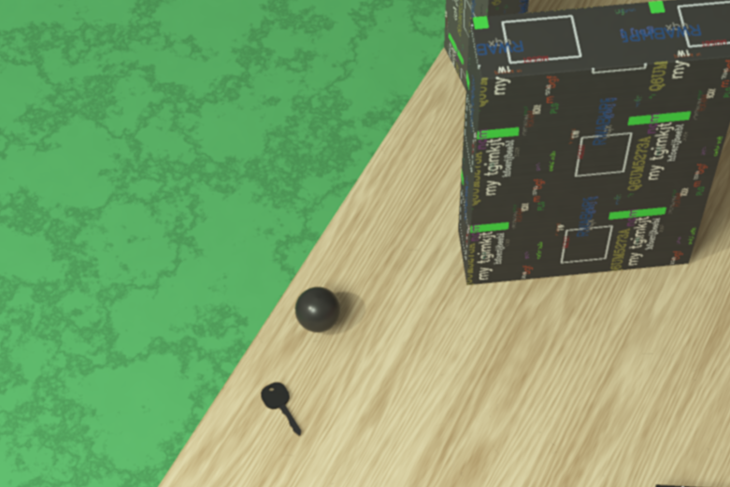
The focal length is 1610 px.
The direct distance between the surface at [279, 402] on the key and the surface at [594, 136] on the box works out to 0.3 metres.
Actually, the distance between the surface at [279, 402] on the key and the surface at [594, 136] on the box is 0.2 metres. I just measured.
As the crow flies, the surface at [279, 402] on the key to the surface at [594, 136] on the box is 0.2 metres.
